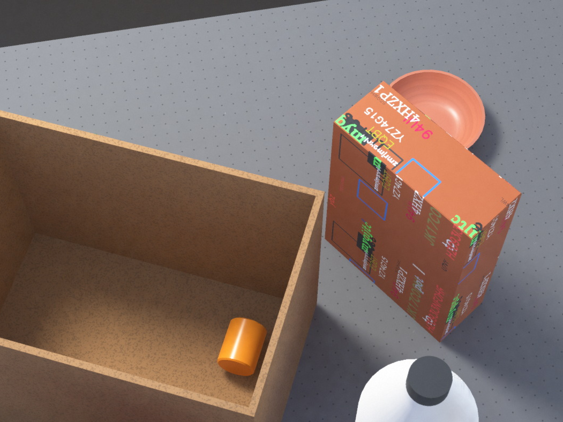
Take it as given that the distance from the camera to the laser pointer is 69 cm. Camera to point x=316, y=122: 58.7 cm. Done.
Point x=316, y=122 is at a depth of 58.7 cm.
